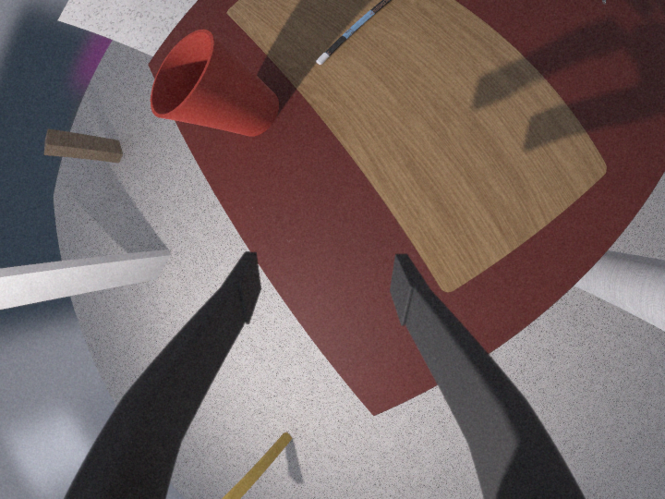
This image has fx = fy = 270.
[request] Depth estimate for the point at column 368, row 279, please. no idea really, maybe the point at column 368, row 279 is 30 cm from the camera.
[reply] The depth is 22.9 cm.
